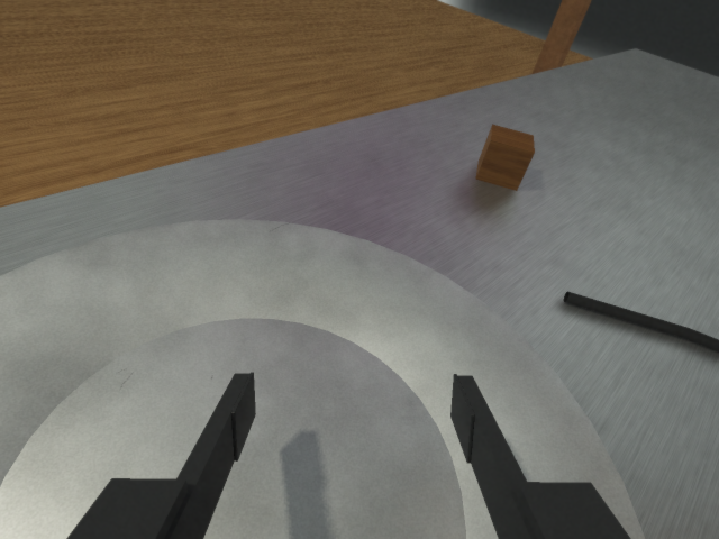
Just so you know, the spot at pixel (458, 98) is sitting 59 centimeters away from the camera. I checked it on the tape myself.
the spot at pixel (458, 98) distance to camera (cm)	59
